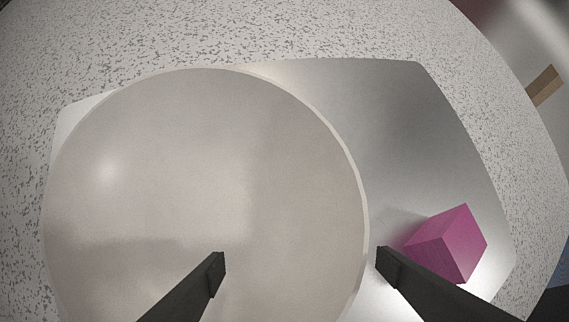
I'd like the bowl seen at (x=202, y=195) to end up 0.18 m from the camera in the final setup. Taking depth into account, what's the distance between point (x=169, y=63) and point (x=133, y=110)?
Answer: ~0.096 m
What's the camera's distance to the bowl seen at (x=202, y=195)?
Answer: Roughly 0.148 m.
